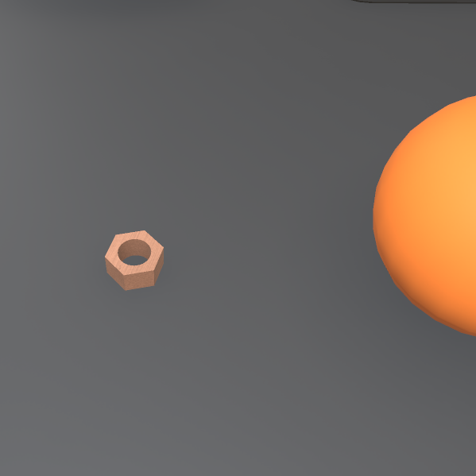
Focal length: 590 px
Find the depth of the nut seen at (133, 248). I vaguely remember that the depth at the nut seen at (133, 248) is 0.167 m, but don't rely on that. Approx. 0.229 m
